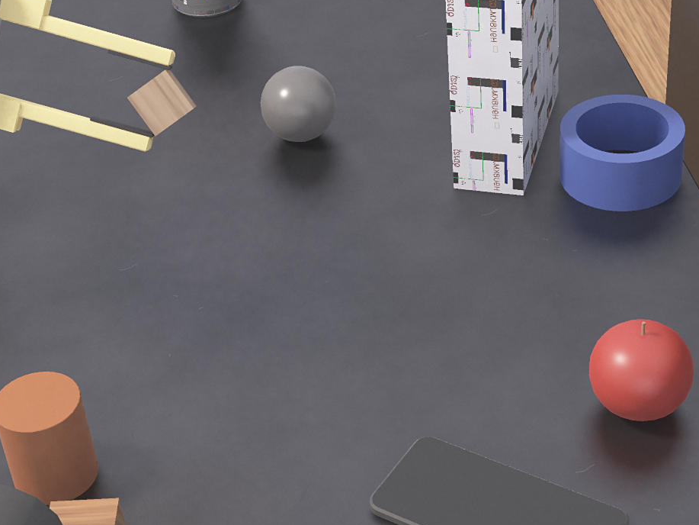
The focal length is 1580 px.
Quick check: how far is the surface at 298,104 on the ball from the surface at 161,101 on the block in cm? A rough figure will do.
32 centimetres.
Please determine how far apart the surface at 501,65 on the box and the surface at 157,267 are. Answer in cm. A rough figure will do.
32 centimetres.
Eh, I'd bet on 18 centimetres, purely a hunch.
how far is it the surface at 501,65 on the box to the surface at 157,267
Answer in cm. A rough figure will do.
32 centimetres.
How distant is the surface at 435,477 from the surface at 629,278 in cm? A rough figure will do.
26 centimetres.
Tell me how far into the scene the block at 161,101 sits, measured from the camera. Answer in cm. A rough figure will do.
105 centimetres.
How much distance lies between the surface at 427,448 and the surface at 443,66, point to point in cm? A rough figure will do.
51 centimetres.
